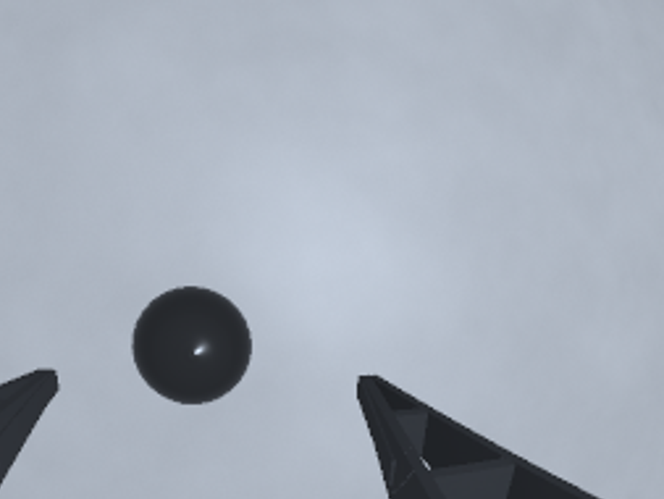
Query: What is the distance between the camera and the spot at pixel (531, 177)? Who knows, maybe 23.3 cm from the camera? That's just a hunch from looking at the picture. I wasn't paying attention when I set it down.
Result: 18.9 cm
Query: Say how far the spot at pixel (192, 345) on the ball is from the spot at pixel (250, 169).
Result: 6.4 cm
